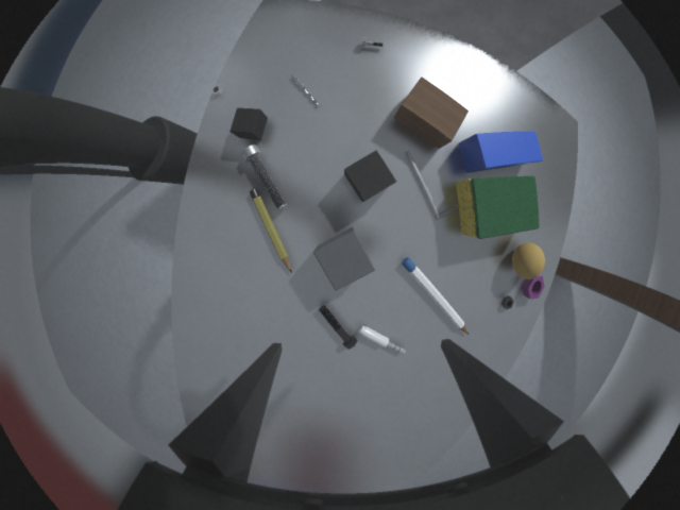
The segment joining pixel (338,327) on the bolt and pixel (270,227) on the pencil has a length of 13.4 cm.
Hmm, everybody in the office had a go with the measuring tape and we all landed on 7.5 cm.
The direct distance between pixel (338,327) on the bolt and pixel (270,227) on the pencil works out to 7.5 cm.
